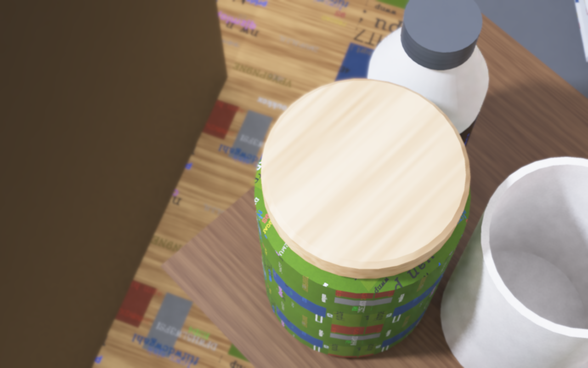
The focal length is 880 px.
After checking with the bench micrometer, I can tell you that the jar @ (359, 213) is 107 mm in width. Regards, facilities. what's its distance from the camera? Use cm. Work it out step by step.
Real size ~ 10.7 cm (as stated)
Opposite edges: (257, 218), (467, 218)
Size in pixels = 467 - 257 = 210 px
Distance from the camera = focal length * real size / size in pixels = 880 * 10.7 / 210 = 44.8 cm
